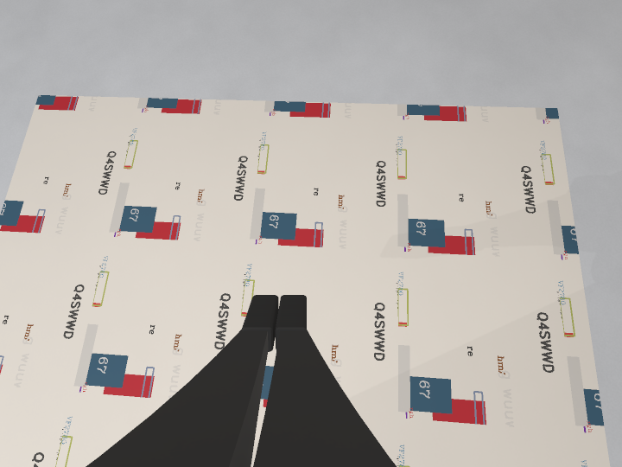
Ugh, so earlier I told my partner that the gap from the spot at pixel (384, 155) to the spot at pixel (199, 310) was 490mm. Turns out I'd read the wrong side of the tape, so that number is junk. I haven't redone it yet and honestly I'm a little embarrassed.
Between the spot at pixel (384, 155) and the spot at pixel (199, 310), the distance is 124mm.
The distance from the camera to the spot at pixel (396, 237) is 174mm.
